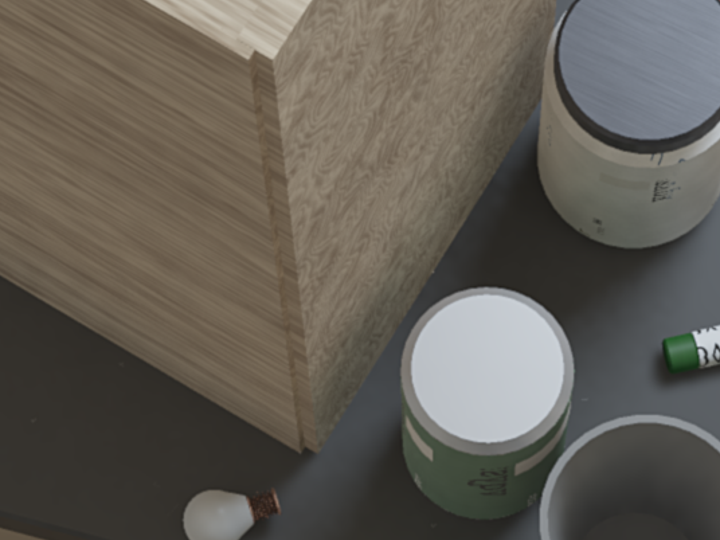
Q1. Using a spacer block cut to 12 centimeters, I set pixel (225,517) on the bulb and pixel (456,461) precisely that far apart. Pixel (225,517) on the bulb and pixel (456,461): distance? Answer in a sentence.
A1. That's given as 12 centimeters.

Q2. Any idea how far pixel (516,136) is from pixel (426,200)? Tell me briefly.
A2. Straight line: 13 centimeters.

